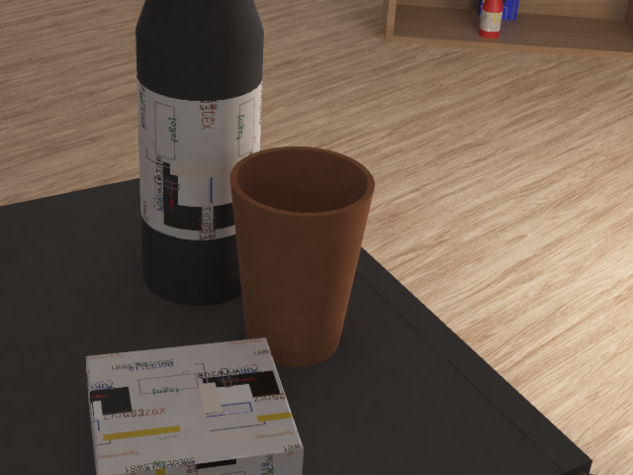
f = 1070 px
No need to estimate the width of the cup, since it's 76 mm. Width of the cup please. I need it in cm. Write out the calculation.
Physical span ≈ 7.6 cm (given)
No estimate is needed, so the answer is 7.6 cm.
